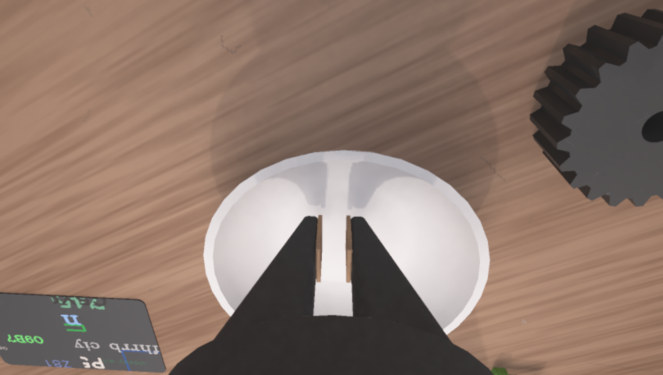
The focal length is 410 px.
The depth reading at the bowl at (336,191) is 14.5cm.
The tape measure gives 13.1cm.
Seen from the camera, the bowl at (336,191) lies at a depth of 13.1cm.
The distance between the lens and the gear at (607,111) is 9.7cm.
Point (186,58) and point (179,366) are 8.3cm apart.
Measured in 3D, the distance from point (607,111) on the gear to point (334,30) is 7cm.
